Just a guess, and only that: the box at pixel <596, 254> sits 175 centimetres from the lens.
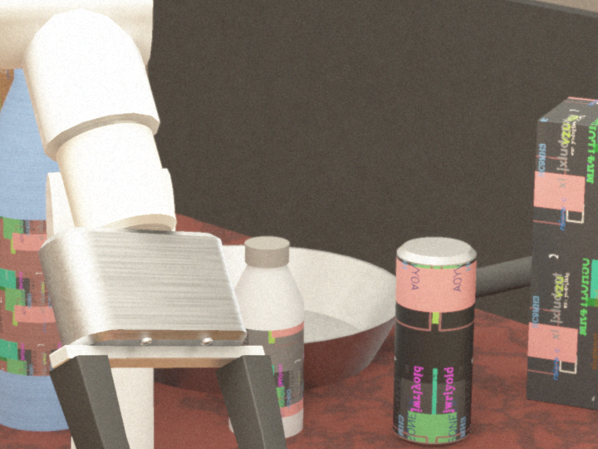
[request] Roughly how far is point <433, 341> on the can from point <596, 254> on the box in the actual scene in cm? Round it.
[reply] I get 14 centimetres.
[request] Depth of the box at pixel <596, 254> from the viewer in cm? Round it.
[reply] 164 centimetres.
